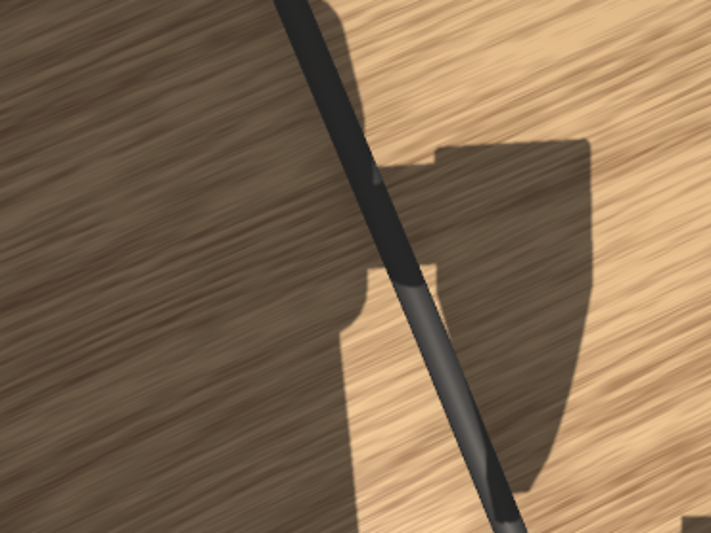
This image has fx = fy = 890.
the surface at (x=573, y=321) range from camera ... 17.8 cm
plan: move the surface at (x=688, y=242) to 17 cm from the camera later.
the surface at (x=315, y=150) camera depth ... 17.1 cm
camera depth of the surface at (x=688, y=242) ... 18.4 cm
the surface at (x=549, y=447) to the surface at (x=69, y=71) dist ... 11.6 cm
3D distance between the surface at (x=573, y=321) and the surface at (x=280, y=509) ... 6.8 cm
